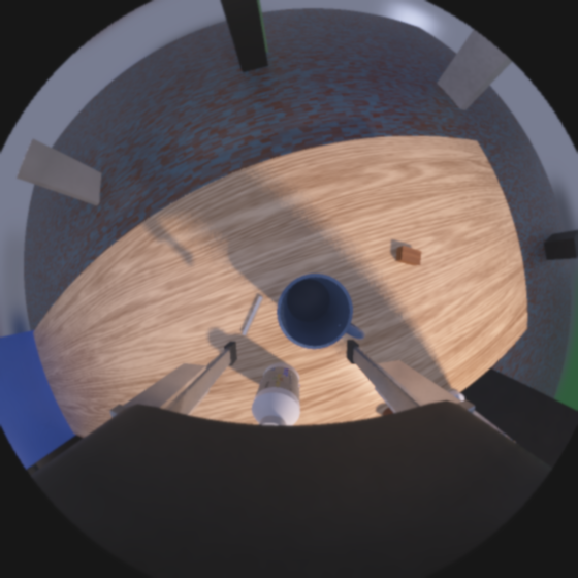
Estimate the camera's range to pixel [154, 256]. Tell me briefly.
The camera is separated from pixel [154, 256] by 294 millimeters.
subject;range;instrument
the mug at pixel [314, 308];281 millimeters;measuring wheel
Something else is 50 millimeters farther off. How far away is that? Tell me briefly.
Going by the figure you gave, it's 331 millimeters.
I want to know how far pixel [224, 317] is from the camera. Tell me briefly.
Pixel [224, 317] has a depth from the camera of 291 millimeters.
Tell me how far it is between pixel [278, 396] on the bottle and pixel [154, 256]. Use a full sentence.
From pixel [278, 396] on the bottle to pixel [154, 256] it is 305 millimeters.
